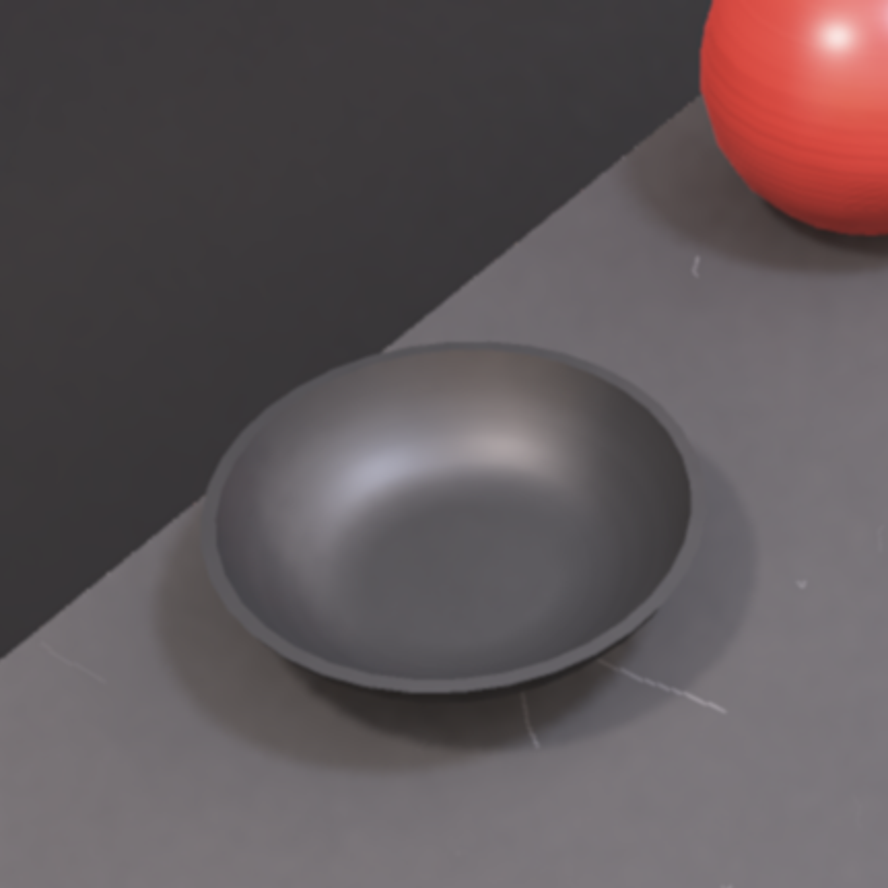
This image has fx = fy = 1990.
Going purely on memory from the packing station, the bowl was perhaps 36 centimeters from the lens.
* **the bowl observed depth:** 43 centimeters
